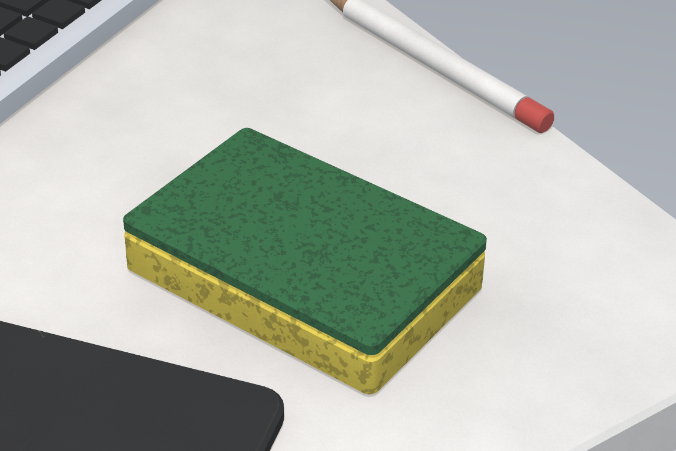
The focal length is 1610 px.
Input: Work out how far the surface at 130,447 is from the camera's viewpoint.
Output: ~50.7 cm
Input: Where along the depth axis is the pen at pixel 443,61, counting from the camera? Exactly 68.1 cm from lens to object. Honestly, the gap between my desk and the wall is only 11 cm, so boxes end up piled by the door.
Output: 68.1 cm
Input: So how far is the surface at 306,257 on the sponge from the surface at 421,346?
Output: ~5 cm
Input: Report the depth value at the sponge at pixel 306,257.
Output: ~55.4 cm
